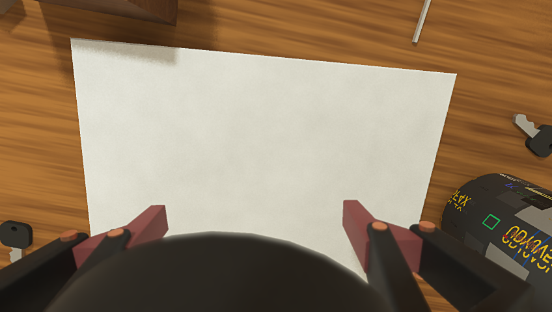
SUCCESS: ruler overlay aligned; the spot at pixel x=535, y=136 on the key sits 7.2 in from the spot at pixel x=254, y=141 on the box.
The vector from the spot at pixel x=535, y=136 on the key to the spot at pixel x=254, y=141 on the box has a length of 7.2 in.
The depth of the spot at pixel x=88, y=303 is 1.2 in.
